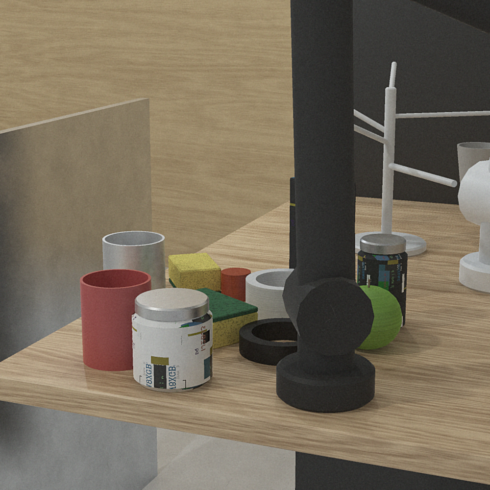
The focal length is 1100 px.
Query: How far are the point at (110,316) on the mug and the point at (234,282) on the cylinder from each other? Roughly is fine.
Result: 30 cm.
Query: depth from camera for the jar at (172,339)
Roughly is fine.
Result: 117 cm.
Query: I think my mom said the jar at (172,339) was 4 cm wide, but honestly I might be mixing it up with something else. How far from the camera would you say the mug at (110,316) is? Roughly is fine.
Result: 124 cm.
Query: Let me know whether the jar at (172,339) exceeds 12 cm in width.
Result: No.
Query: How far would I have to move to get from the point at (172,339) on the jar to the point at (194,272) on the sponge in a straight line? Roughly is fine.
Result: 35 cm.
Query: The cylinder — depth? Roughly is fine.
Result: 150 cm.
